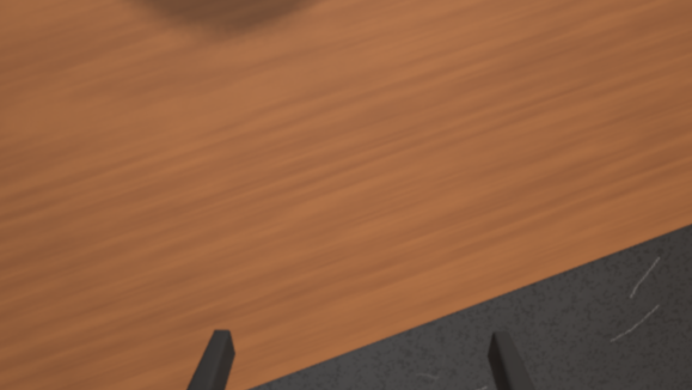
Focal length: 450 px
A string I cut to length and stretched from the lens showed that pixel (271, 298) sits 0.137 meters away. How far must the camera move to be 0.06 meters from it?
0.077 meters

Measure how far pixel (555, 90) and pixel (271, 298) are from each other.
0.105 meters

